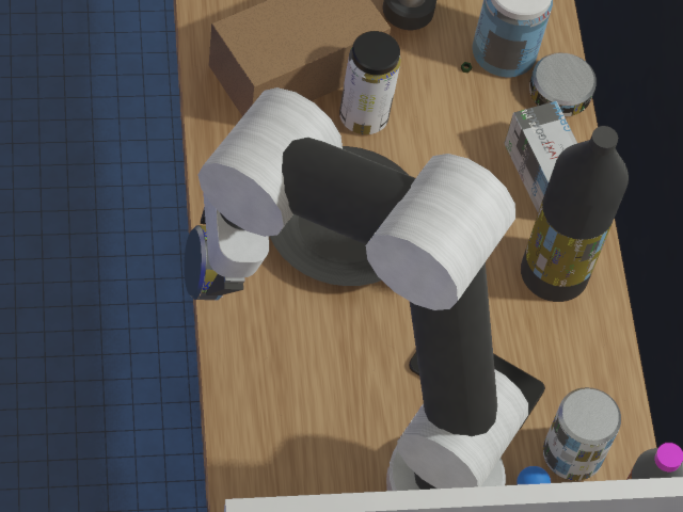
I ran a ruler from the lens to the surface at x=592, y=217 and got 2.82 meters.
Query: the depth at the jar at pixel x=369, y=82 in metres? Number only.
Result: 3.02
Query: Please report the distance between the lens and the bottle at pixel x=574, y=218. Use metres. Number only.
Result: 2.83
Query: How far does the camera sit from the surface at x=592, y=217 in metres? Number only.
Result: 2.82
